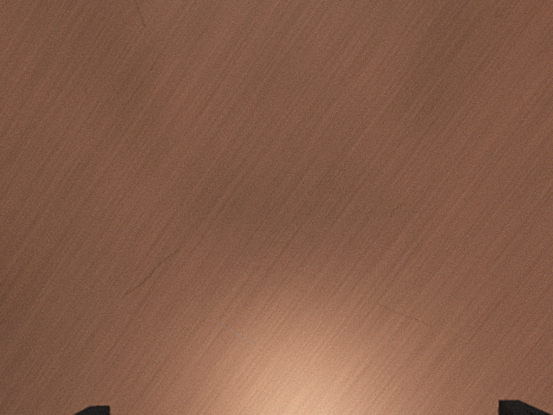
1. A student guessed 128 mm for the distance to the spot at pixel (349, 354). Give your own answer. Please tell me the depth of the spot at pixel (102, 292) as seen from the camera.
Its depth is about 164 mm.
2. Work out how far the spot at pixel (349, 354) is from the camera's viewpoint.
The spot at pixel (349, 354) sits about 165 mm away.
